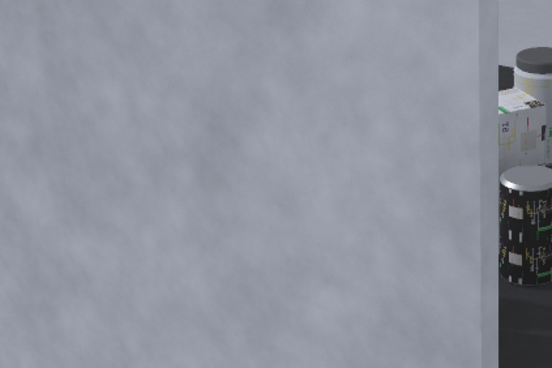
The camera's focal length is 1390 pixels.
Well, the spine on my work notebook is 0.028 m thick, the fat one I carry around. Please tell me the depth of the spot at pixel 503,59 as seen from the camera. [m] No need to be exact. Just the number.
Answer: 5.1
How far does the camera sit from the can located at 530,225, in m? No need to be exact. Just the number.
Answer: 1.5
